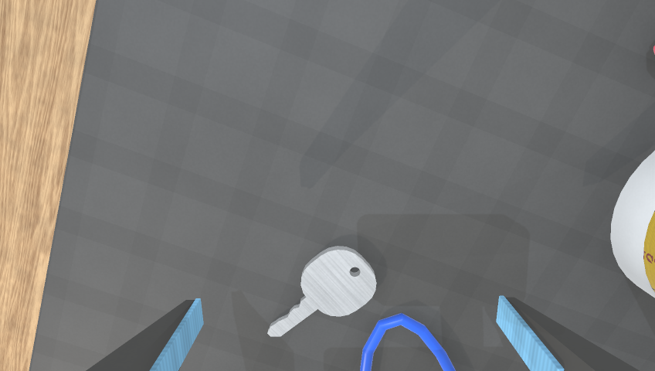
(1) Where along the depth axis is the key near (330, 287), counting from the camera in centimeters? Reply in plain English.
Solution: The camera is separated from the key near (330, 287) by 13.9 centimeters.
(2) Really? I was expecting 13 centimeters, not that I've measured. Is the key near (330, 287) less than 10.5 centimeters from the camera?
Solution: no
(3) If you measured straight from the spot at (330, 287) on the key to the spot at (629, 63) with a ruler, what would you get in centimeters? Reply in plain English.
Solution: Measured in 3D, the distance from the spot at (330, 287) on the key to the spot at (629, 63) is 12.5 centimeters.
